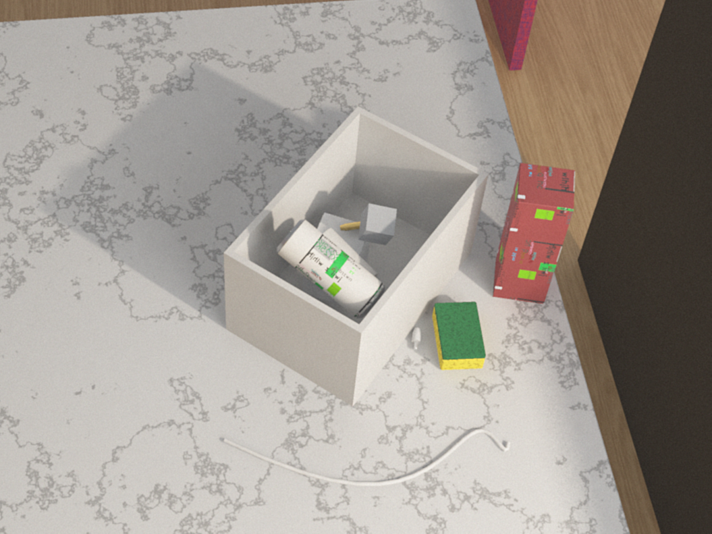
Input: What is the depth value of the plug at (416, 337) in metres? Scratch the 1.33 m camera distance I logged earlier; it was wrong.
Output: 1.7 m.
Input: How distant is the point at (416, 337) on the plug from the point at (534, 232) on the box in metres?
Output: 0.21 m.
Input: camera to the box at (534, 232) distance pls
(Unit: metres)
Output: 1.63 m.
